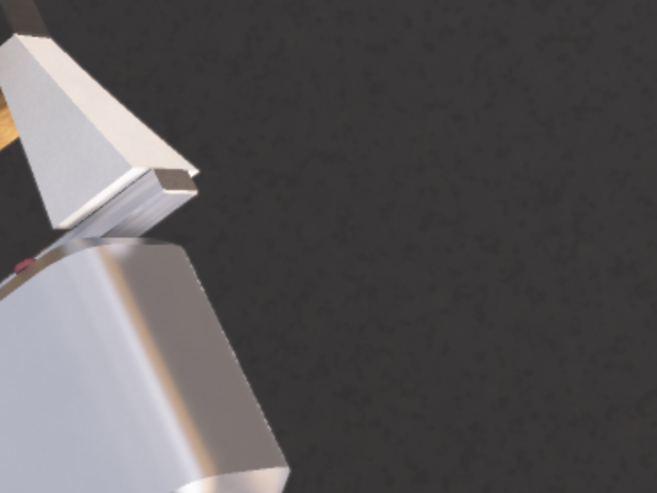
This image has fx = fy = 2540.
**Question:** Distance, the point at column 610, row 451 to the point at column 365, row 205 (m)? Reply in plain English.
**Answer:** The vector from the point at column 610, row 451 to the point at column 365, row 205 has a length of 0.211m.

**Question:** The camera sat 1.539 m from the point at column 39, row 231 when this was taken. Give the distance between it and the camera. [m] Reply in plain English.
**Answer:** The z-distance from the camera to the point at column 39, row 231 is 1.539m.

